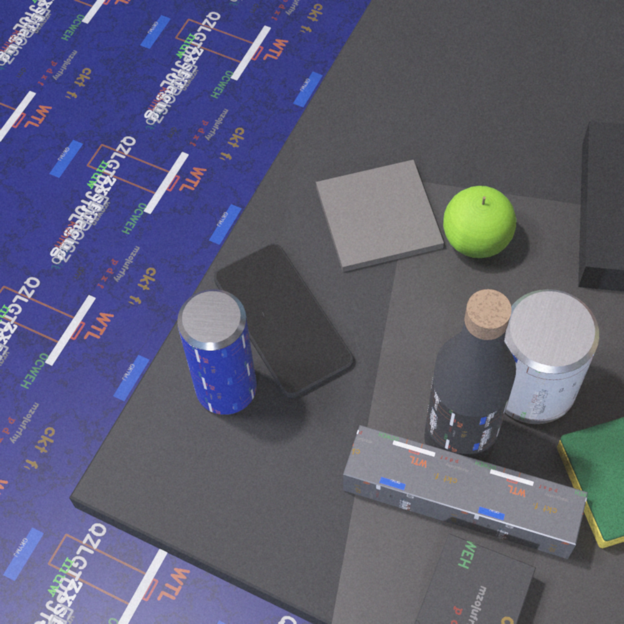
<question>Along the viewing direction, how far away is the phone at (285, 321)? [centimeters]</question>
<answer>105.6 cm.</answer>
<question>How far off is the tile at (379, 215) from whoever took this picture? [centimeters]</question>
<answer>110.3 cm.</answer>
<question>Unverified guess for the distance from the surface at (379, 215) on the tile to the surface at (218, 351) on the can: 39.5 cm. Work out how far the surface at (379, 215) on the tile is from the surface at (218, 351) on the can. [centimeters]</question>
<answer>26.3 cm.</answer>
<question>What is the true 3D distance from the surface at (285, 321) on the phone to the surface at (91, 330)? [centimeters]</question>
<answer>104.5 cm.</answer>
